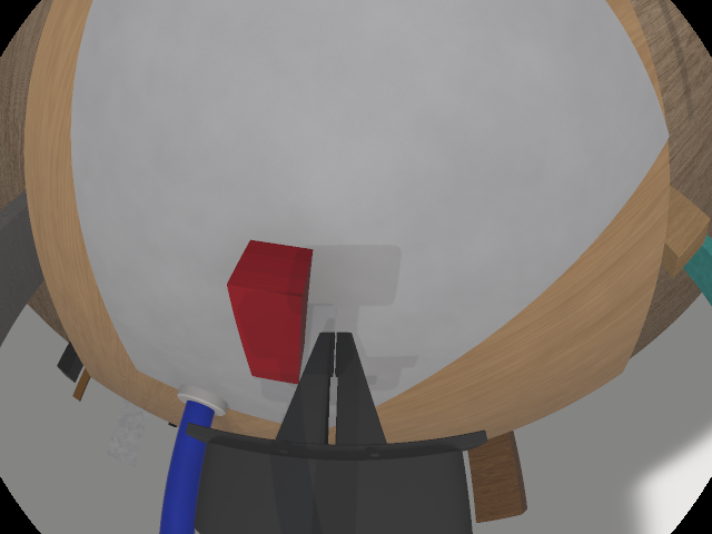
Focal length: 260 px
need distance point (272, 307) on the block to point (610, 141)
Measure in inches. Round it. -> approx 9 inches
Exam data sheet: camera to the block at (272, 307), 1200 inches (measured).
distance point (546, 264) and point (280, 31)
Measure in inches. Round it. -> 8 inches or so.
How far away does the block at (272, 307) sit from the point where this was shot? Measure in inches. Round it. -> That 1200 inches doesn't fit this picture. I'd estimate 5 inches.
